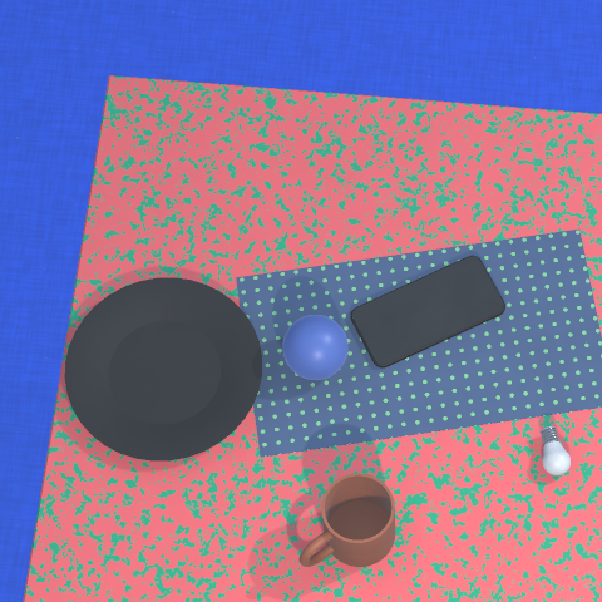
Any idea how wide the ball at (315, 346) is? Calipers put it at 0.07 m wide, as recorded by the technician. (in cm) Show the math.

True size = 7.0 cm (as stated)
So the width is 7.0 cm.
